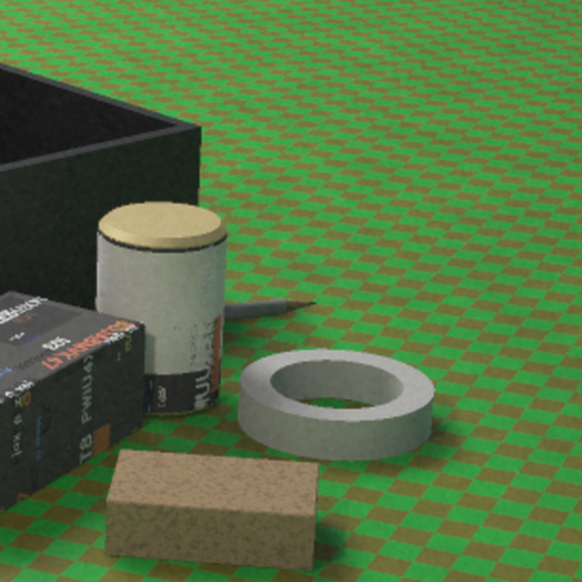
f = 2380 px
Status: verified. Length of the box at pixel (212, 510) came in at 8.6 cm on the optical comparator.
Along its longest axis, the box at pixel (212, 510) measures 8.6 cm.
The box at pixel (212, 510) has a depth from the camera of 99.2 cm.
